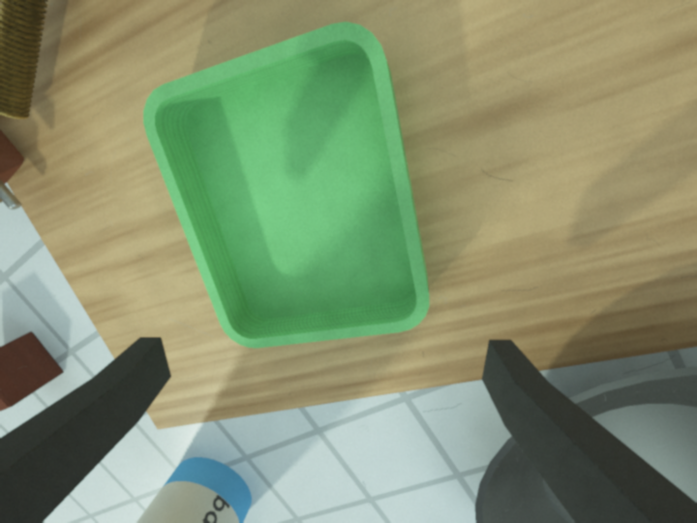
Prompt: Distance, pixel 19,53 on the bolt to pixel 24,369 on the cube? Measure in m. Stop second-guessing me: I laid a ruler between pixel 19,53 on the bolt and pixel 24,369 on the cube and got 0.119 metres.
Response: 0.119 metres

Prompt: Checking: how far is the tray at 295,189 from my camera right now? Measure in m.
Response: That's 0.101 metres.

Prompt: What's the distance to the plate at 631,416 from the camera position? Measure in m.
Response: 0.105 metres.

